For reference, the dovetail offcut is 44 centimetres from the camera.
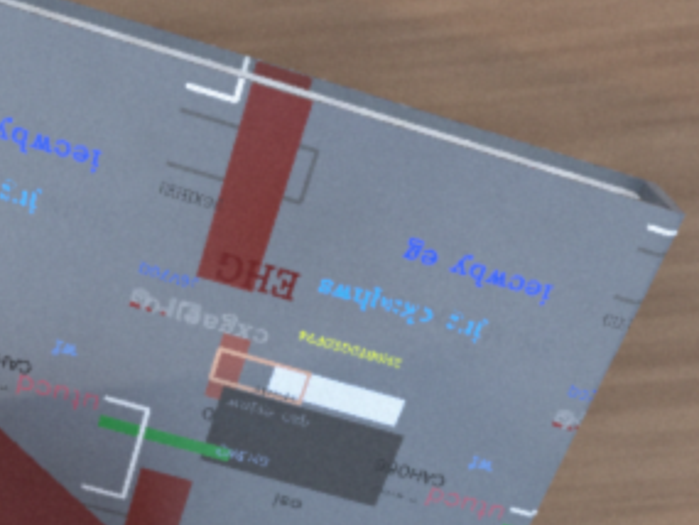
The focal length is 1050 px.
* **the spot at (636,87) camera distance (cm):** 15.4
